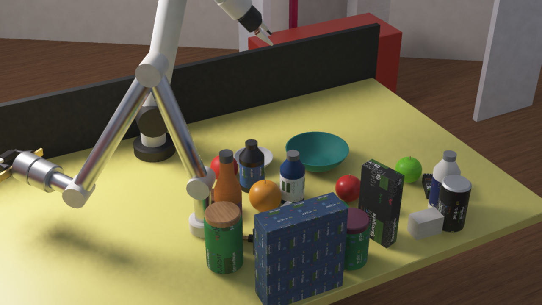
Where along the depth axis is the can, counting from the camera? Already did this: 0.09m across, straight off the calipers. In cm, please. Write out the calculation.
True span: about 9.0 cm, as given
Edges: (438, 201), (467, 206)
Apparent span = sqrt((467 - 438)^2 + (206 - 201)^2) = 29 px
Focal length: about 680 px
Depth = focal length * true span / apparent span = 680 * 9.0 / 29 = 211.0 cm
